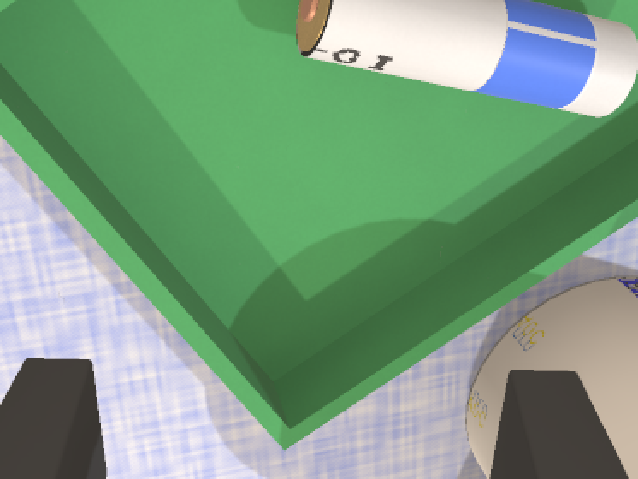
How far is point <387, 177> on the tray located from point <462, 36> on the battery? 45 millimetres
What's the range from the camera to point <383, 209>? 220 millimetres
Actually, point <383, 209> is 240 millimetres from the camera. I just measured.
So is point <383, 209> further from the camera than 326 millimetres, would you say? no
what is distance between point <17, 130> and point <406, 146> 96 millimetres
